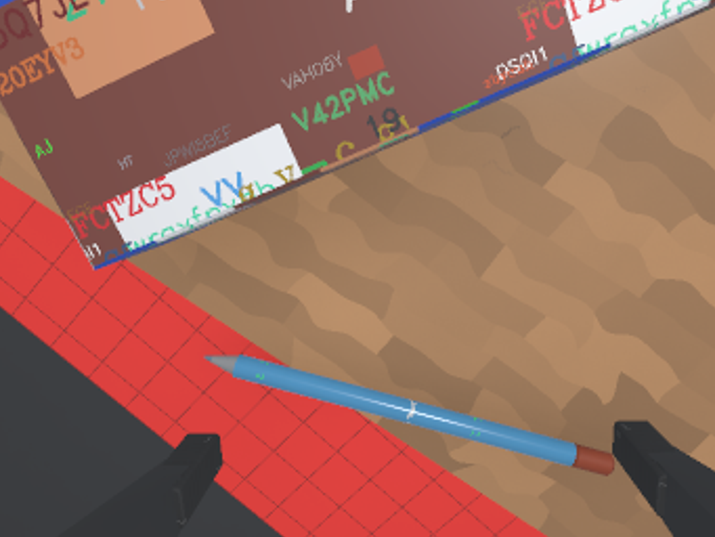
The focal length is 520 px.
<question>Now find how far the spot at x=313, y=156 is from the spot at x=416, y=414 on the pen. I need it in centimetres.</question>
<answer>8.5 cm</answer>
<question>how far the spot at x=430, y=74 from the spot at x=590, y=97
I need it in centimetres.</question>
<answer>5.8 cm</answer>
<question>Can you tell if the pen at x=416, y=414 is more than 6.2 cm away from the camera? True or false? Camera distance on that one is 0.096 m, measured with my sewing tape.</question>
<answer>true</answer>
